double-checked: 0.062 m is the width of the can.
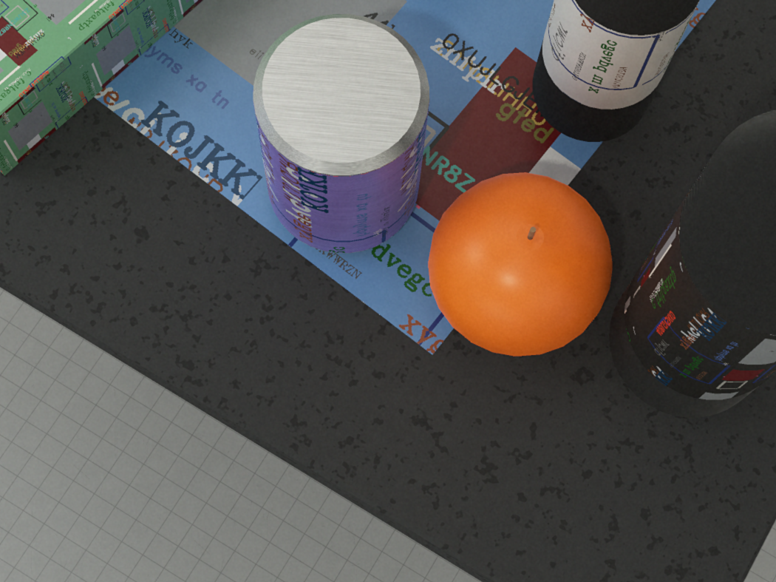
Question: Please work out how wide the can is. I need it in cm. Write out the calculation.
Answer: True size ≈ 6.2 cm (given)
There's nothing to calculate: the width is 6.2 cm.
